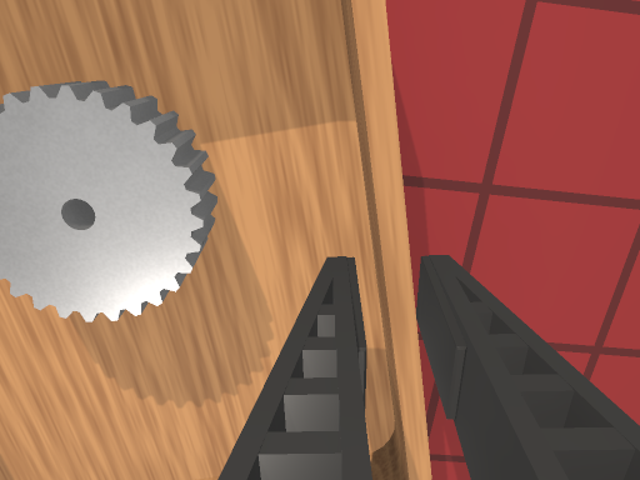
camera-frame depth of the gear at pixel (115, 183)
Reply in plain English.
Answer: Approximately 0.093 m.
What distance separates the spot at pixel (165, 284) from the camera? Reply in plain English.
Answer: Its depth is about 0.101 m.
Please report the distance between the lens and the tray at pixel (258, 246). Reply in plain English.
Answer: It's 0.117 m away.
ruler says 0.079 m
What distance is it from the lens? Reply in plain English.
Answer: Depth: 0.079 m.
